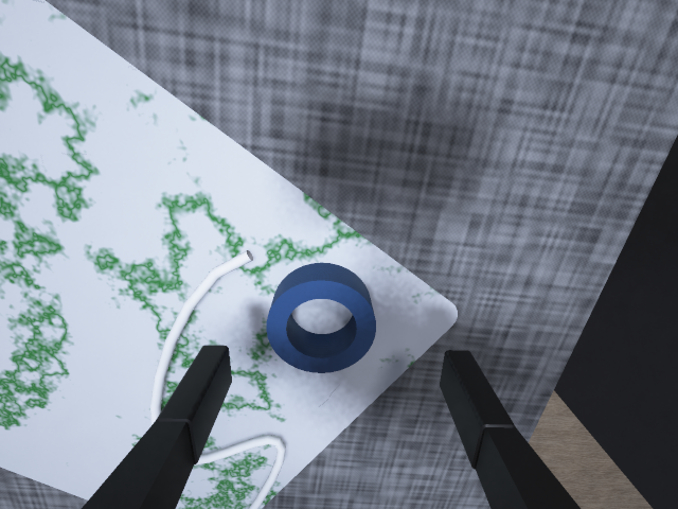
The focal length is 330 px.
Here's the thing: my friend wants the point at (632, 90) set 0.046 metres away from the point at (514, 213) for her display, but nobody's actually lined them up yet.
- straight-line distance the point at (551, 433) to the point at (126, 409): 1.362 metres
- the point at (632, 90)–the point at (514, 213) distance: 0.064 metres
